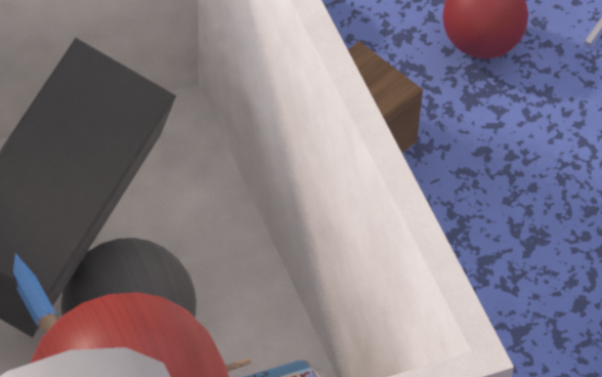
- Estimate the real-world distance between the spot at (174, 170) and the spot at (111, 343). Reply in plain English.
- Close to 243 mm.
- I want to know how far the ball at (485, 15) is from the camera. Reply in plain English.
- The camera is 1139 mm from the ball at (485, 15).
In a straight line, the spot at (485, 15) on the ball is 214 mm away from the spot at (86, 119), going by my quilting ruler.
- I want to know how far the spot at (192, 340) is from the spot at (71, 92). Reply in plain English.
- It comes to 162 mm.
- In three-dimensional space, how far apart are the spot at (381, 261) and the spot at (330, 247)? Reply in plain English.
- It comes to 67 mm.
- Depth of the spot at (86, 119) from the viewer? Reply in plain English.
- 998 mm from the camera.
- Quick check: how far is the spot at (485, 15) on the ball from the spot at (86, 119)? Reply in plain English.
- The answer is 214 mm.
